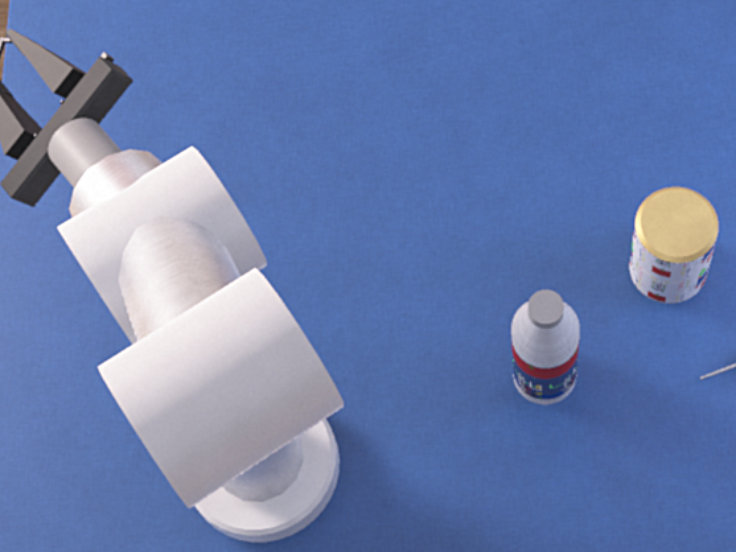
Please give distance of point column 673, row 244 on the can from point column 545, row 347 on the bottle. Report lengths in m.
That's roughly 0.16m.

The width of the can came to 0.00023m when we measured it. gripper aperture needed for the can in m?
Roughly 0.07m. The 0.00023m figure must have the wrong number or unit.

